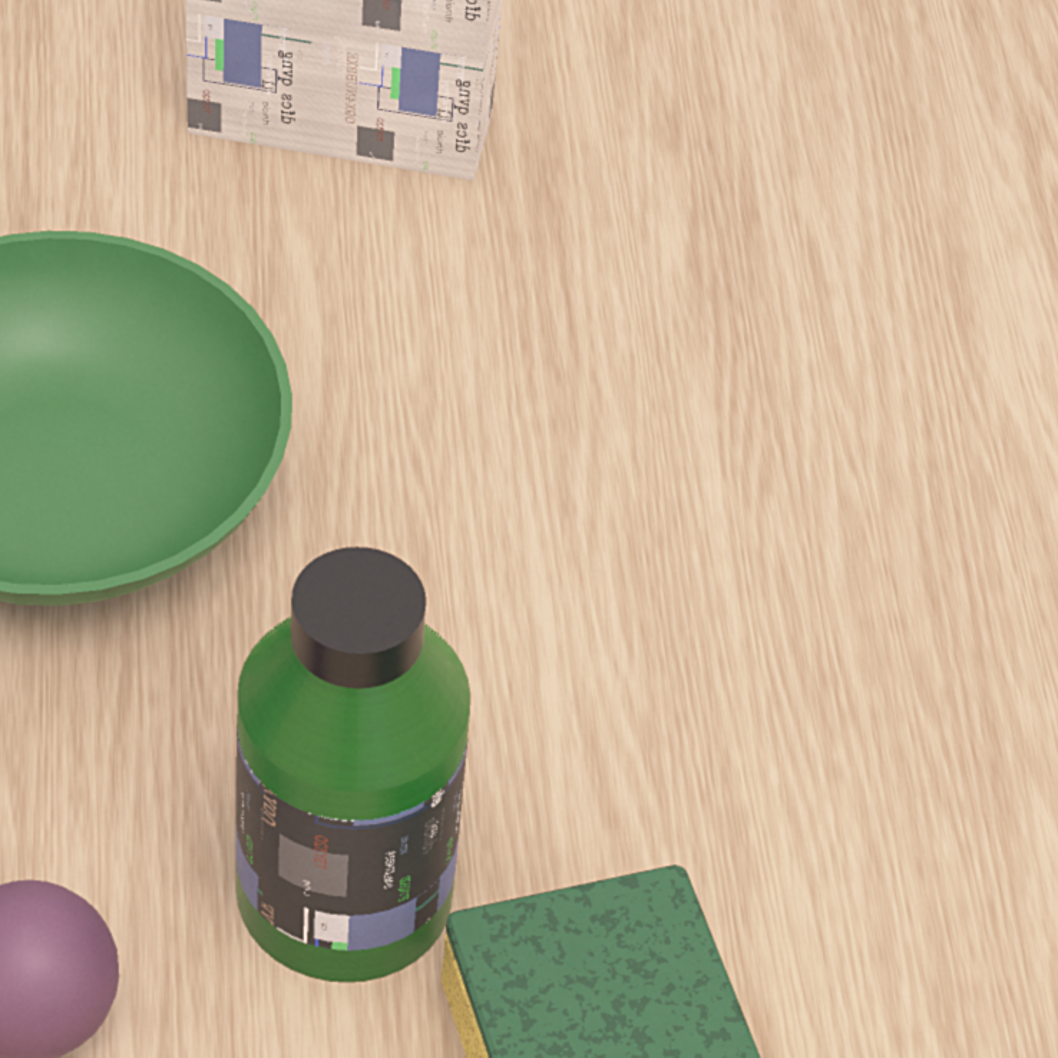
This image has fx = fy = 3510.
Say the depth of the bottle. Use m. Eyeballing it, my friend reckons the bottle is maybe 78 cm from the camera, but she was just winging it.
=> 0.788
